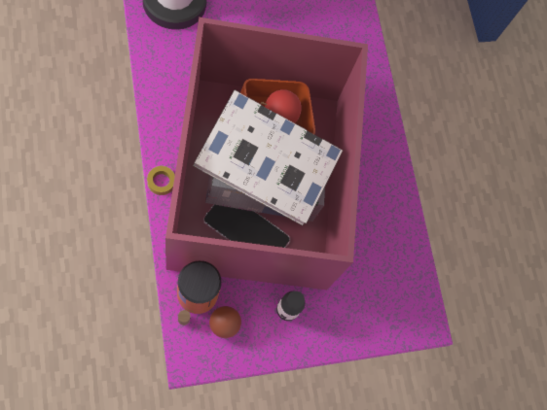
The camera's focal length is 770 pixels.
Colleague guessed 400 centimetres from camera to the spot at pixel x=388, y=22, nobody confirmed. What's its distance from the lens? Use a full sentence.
In camera coordinates, the spot at pixel x=388, y=22 has a depth of 253 centimetres.
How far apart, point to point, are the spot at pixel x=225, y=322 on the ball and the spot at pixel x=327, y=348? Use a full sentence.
Taking depth into account, the spot at pixel x=225, y=322 on the ball and the spot at pixel x=327, y=348 are 20 centimetres apart.
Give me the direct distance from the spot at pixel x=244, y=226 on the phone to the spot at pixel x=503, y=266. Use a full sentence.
Between the spot at pixel x=244, y=226 on the phone and the spot at pixel x=503, y=266, the distance is 116 centimetres.
